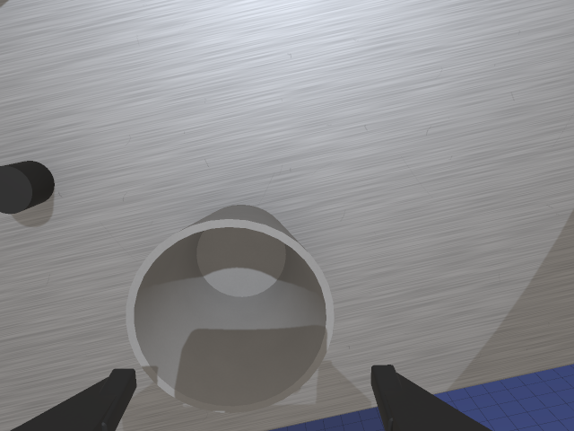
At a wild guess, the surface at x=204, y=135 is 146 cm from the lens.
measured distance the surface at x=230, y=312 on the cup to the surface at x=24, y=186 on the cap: 12 cm
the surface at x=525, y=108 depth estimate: 26 cm
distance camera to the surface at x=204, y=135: 26 cm
